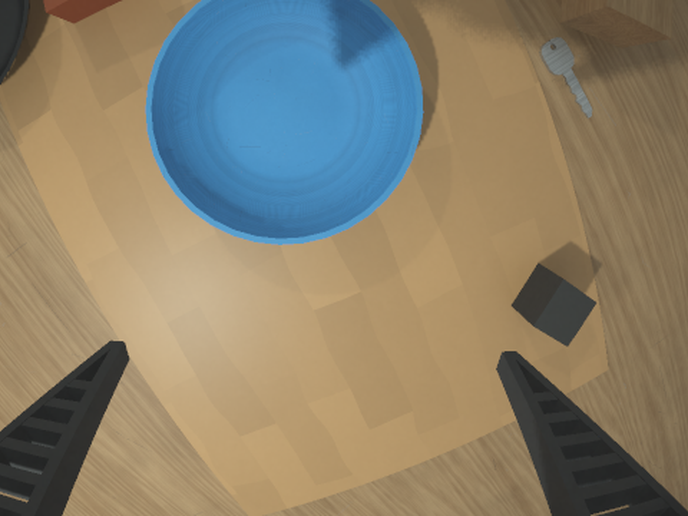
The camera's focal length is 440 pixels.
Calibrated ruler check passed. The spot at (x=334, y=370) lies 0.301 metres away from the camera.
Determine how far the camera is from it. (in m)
It's 0.301 metres away.
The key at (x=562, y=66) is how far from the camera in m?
0.252 metres.
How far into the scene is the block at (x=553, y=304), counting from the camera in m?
That's 0.26 metres.
